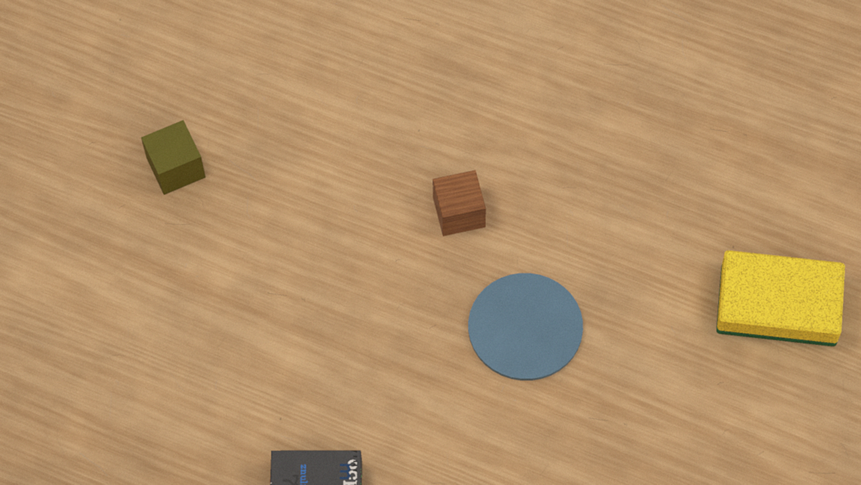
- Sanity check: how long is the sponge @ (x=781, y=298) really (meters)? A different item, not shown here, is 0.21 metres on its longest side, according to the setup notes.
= 0.09
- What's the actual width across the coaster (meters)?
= 0.09
